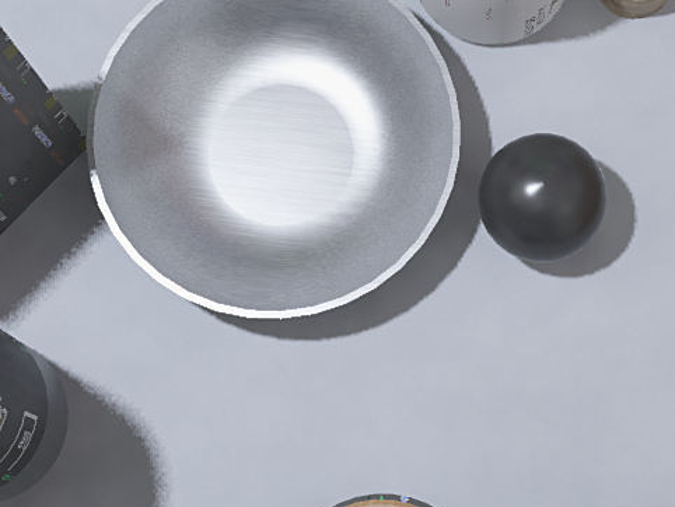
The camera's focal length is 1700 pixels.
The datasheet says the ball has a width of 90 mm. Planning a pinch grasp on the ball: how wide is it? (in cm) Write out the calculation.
Real size = 9.0 cm (your figure)
No estimate is needed, so the answer is 9.0 cm.
